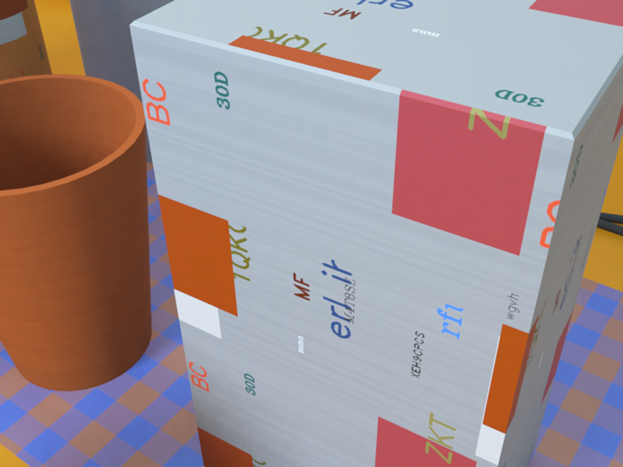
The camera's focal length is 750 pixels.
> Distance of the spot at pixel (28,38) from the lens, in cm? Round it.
That's 43 cm.
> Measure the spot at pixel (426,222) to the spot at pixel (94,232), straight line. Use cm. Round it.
Roughly 13 cm in a straight line.
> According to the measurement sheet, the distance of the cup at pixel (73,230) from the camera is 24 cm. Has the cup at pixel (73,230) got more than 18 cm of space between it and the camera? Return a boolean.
True
